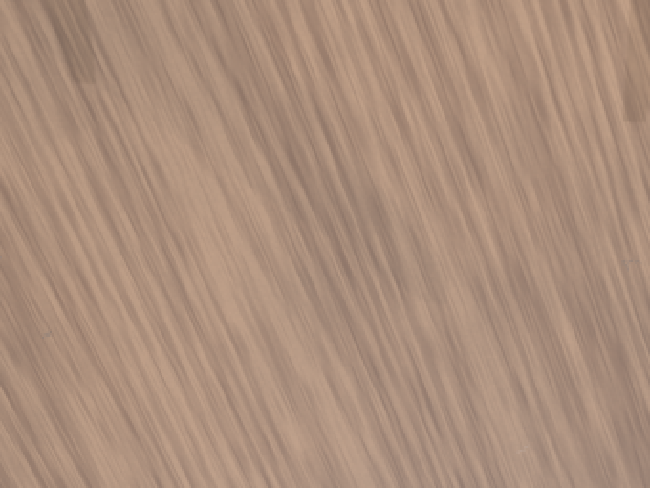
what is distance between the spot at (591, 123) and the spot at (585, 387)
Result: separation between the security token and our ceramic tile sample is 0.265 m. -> Approximately 0.052 m.
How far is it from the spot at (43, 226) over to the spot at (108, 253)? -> Roughly 0.013 m.
